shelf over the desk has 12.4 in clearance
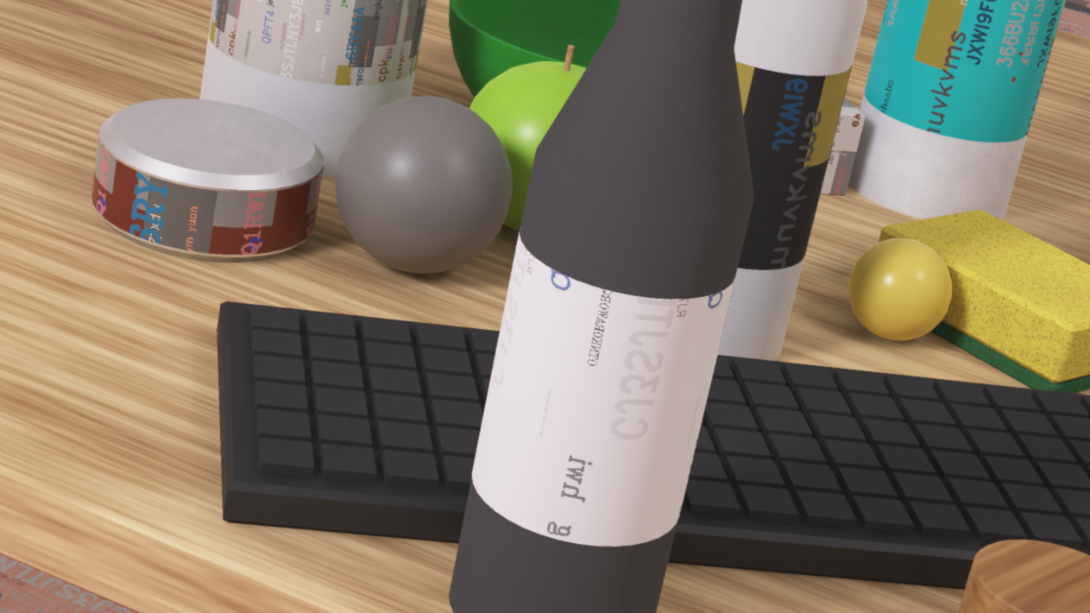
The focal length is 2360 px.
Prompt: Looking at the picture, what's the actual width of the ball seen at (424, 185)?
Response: 2.6 in

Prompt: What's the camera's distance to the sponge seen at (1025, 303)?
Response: 35.3 in

